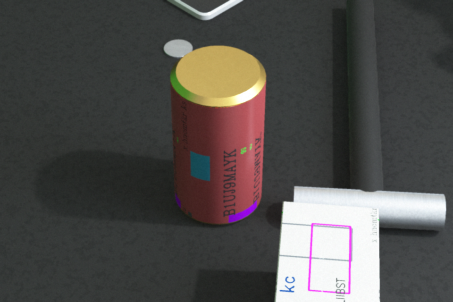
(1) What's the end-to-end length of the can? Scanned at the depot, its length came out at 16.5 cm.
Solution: That's given as 16.5 cm.
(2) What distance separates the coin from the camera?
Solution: The depth is 115.7 cm.
